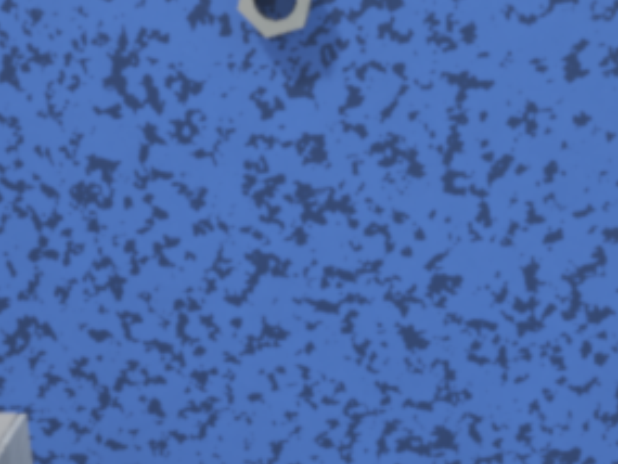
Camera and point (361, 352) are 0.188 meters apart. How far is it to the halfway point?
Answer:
Going by the figure you gave, it's 0.094 meters.
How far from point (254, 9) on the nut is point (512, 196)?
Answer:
I get 0.063 meters.
